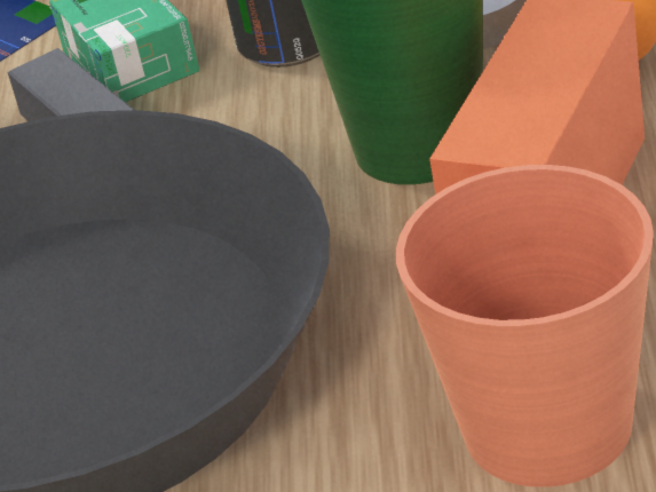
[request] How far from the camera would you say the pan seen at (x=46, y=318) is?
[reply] 868 mm.
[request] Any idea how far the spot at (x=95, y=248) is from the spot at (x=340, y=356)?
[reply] 140 mm.
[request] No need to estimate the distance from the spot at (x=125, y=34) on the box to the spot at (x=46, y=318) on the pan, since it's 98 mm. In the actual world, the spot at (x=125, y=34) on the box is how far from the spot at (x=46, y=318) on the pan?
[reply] 98 mm.
